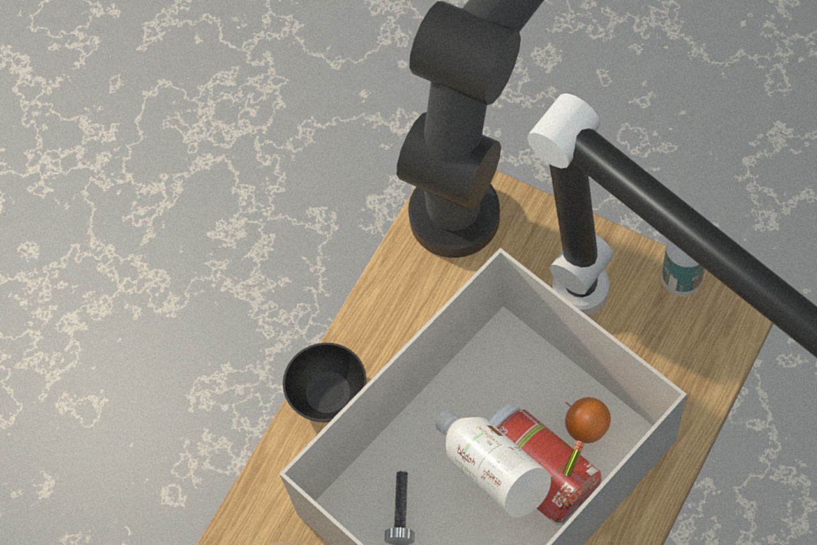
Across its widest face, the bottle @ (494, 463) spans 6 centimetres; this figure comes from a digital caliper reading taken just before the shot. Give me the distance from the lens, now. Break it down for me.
Actual size = 6.0 cm, as given
Edges: (471, 480), (508, 438)
Size in pixels = √((508 - 471)² + (480 - 438)²) = 56 px
Focal length ≈ 1650 px
Distance = focal length · actual size / size in pixels = 1650 · 6.0 / 56 = 176.8 cm
